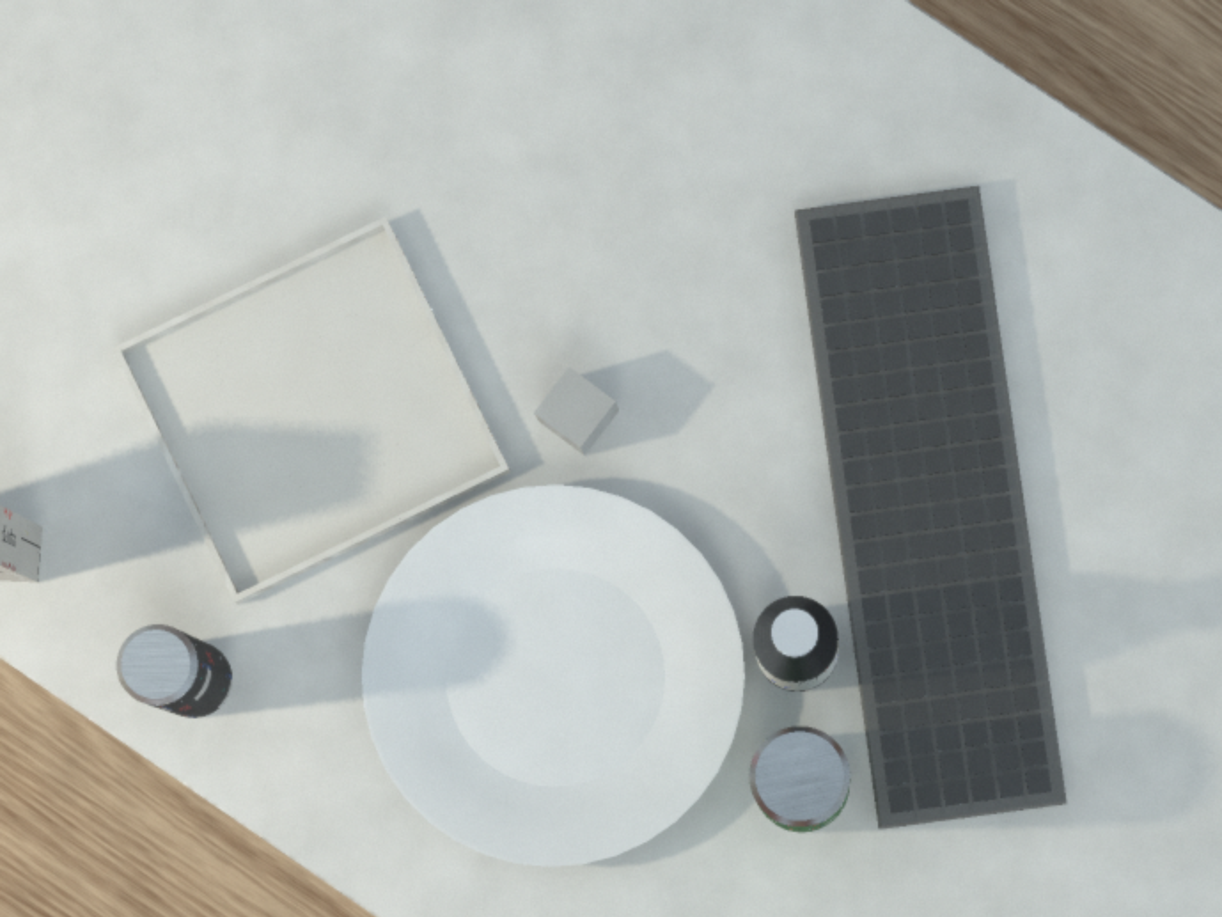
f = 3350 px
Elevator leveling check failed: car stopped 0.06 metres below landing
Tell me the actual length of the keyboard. about 0.43 metres
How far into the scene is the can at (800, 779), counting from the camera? about 2.18 metres
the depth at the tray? about 2.32 metres
